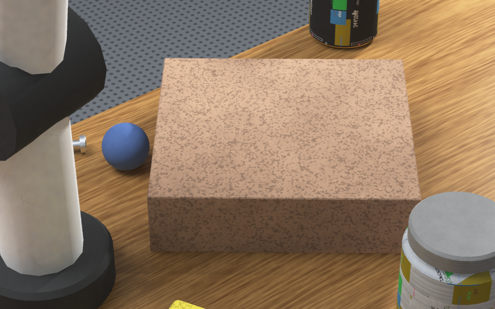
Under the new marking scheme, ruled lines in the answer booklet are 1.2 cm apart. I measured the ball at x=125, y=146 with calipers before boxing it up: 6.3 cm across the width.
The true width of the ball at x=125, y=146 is 6.3 cm.
